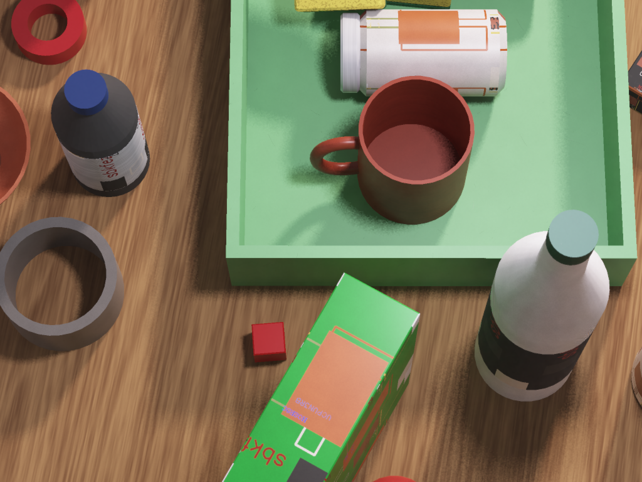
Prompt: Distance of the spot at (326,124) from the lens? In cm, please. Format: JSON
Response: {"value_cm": 142.3}

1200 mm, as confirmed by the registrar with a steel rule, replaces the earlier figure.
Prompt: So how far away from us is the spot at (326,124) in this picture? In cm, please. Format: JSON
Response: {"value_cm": 120}

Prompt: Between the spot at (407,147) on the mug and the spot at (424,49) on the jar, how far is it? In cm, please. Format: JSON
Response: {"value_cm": 7.1}

